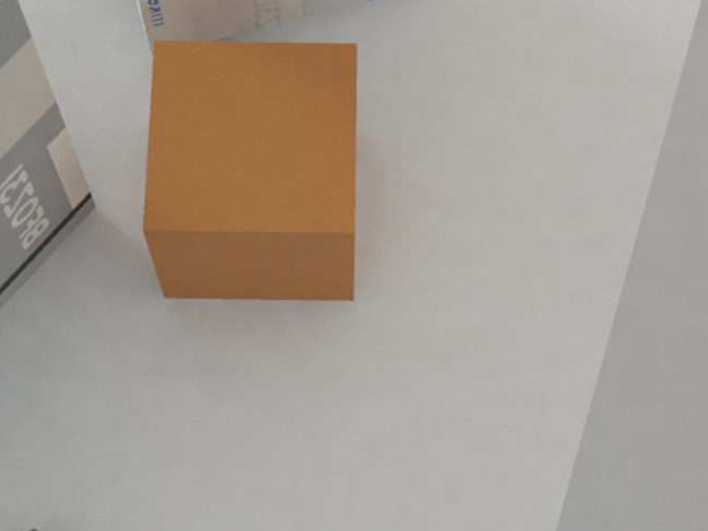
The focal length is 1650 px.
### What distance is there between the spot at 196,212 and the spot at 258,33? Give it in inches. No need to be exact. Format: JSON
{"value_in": 4}

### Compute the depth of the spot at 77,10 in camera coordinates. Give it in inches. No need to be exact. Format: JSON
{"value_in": 20}

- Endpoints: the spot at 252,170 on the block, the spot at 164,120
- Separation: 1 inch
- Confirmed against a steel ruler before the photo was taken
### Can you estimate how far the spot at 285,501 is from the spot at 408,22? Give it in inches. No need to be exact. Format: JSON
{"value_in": 6}

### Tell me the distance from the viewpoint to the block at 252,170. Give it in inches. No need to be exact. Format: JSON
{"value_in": 16}

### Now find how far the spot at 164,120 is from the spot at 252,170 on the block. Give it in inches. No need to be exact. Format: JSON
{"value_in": 1}

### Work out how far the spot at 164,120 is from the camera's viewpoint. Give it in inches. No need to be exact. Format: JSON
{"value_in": 16}

